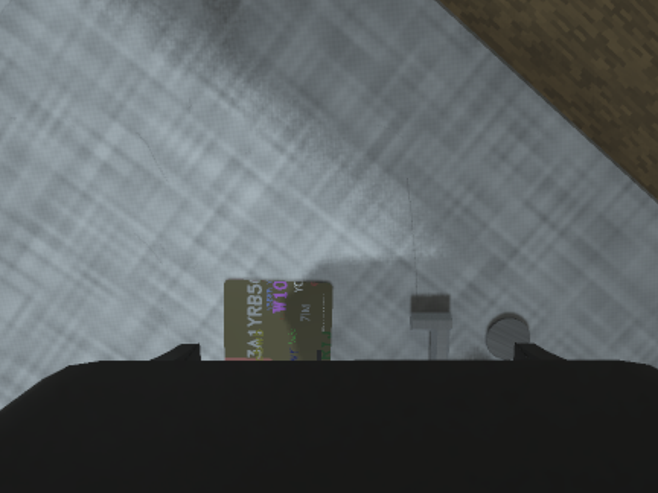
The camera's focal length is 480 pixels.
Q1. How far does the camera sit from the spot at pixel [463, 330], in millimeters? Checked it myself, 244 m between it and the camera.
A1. It looks closer to 244 millimetres, so I'd double-check that 244 m.

